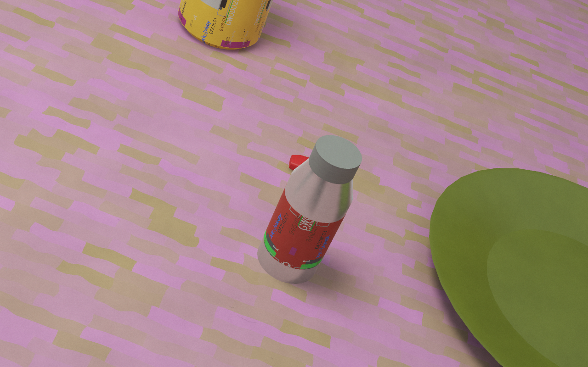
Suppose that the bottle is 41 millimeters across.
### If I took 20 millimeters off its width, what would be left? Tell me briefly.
That comes to 21 millimeters.

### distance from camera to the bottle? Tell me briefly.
519 millimeters.

